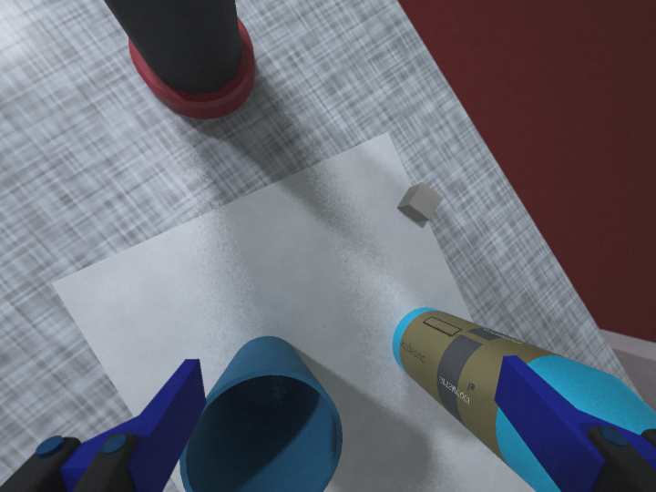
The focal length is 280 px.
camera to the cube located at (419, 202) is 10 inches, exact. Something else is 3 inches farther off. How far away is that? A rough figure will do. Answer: That would be 13 inches.
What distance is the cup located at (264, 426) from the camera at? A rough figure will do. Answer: The depth is 9 inches.
